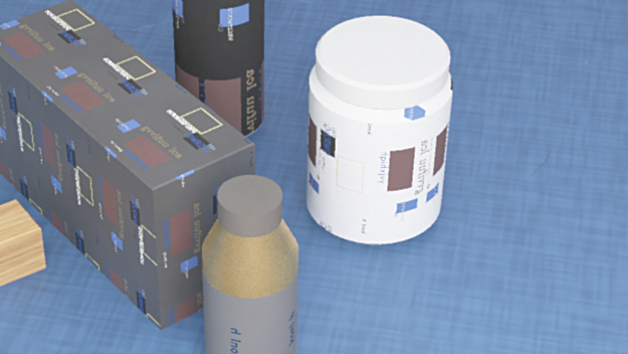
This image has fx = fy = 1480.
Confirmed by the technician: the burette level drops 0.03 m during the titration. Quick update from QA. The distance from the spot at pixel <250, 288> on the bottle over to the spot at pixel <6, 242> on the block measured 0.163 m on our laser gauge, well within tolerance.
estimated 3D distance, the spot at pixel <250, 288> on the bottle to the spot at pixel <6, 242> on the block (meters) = 0.163
